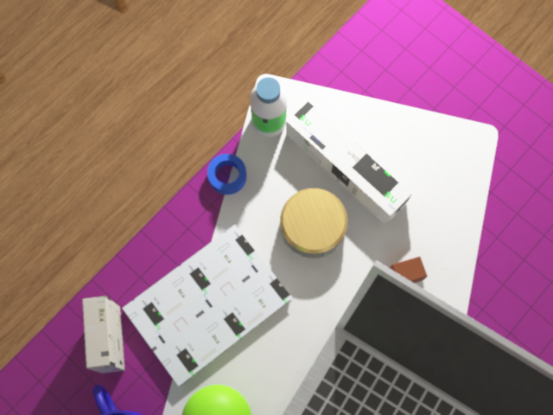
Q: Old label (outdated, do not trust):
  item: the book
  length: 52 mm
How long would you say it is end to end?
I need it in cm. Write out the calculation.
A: Depth ~ 91.5 cm
Endpoints: (151, 347), (262, 260)
Apparent span = sqrt((262 - 151)**2 + (347 - 260)**2) = 141 px
Focal length ~ 740 px
Real span = depth * apparent span / focal length = 91.5 * 141 / 740 = 17.4 cm
